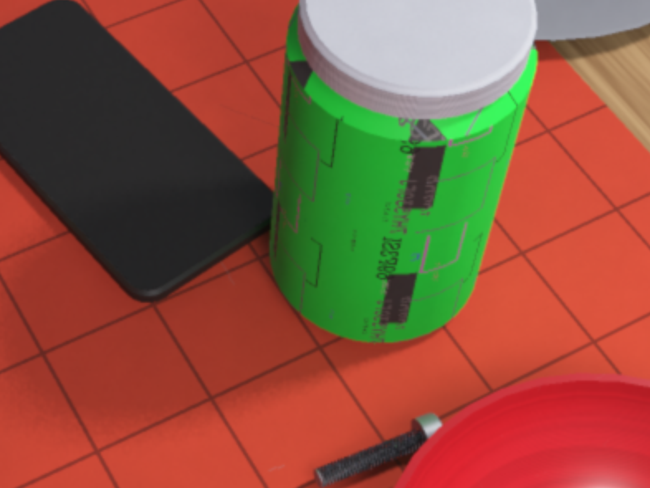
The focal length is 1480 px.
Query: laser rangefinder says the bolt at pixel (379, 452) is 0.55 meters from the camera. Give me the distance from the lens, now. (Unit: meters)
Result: The bolt at pixel (379, 452) sits 0.55 m from the camera.
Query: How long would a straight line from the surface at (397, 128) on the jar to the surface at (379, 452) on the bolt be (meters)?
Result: The segment joining the surface at (397, 128) on the jar and the surface at (379, 452) on the bolt has a length of 0.133 m.
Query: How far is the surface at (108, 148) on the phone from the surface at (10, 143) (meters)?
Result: The direct distance between the surface at (108, 148) on the phone and the surface at (10, 143) works out to 0.042 m.
